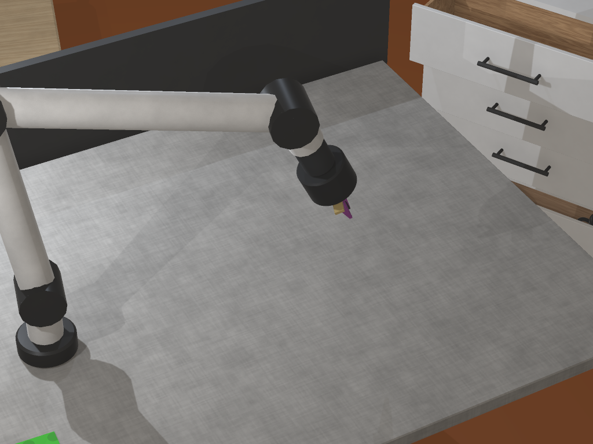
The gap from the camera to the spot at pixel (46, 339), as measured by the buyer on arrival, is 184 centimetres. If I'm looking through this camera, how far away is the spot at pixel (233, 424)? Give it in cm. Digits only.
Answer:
178
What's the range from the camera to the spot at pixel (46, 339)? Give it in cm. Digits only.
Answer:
184
